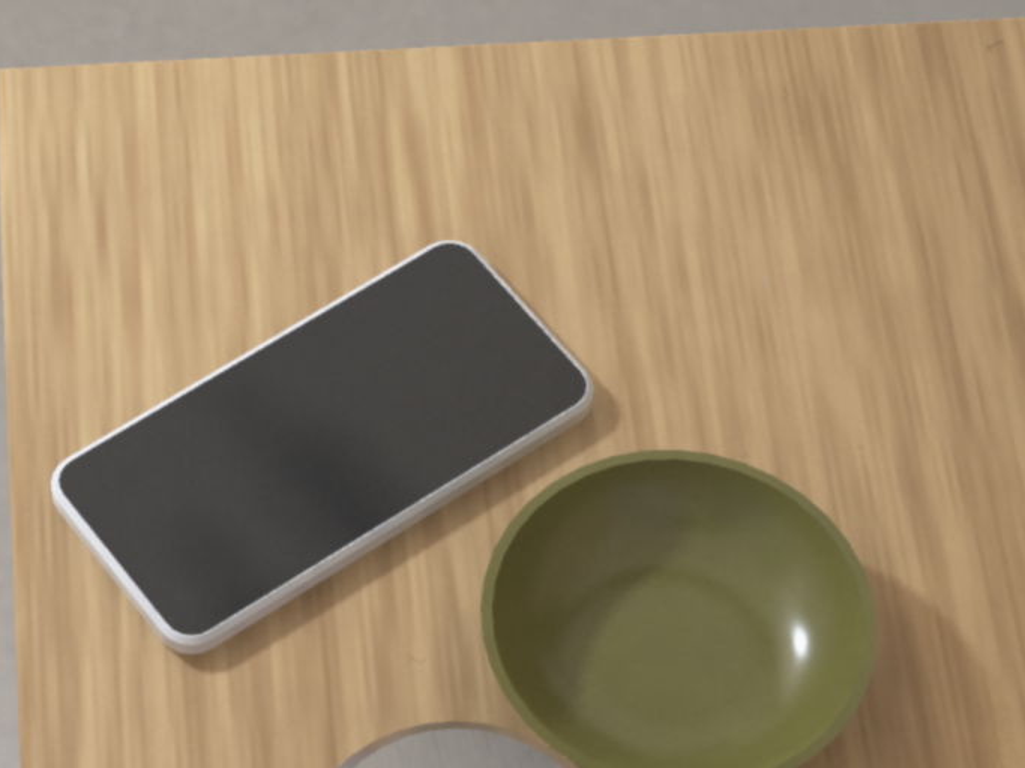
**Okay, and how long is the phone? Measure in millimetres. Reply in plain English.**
The span of the phone along its longest direction is 142 mm.

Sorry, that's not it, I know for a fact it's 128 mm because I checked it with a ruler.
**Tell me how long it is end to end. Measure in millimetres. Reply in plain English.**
The span of the phone along its longest direction is 128 mm.

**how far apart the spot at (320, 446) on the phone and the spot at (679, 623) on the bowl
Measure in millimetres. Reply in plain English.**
Between the spot at (320, 446) on the phone and the spot at (679, 623) on the bowl, the distance is 98 mm.

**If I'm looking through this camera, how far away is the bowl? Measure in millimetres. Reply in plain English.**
The depth at the bowl is 816 mm.

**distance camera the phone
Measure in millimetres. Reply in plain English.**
The depth of the phone is 835 mm.

